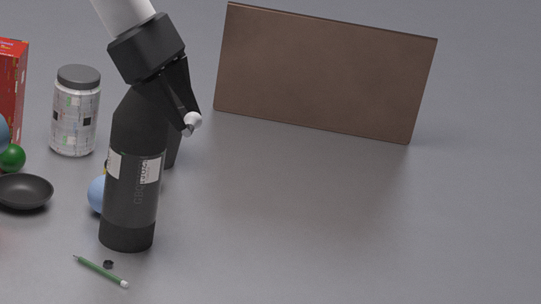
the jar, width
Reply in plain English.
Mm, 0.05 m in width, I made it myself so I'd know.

From what you told me, 0.05 m.

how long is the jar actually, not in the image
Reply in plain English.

0.1 m.

